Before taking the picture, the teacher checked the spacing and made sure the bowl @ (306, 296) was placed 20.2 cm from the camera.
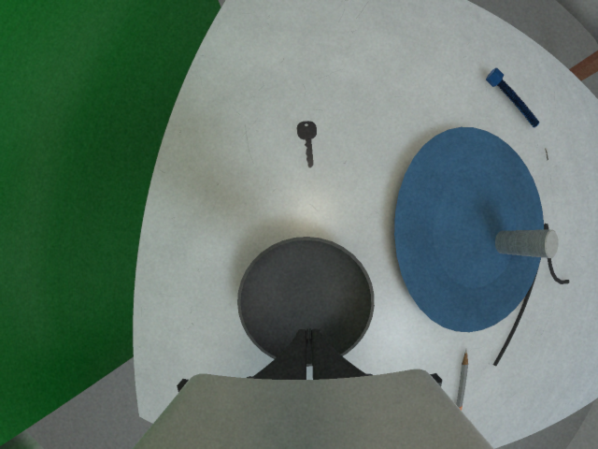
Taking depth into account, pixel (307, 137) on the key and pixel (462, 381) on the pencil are 29.6 cm apart.
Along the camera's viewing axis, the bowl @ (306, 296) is 20.2 cm out.
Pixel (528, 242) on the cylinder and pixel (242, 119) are 27.9 cm apart.
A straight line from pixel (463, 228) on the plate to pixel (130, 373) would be 158.8 cm long.
